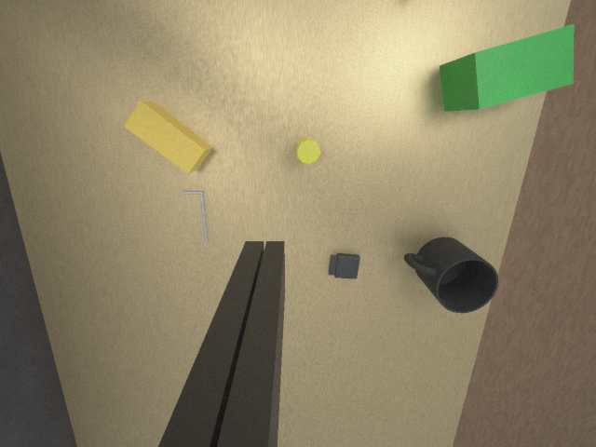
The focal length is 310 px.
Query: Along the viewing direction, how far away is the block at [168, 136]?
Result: 38.8cm.
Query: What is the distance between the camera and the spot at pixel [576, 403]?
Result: 172.8cm.
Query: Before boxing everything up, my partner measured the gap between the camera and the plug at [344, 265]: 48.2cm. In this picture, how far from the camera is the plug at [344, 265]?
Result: 48.2cm.
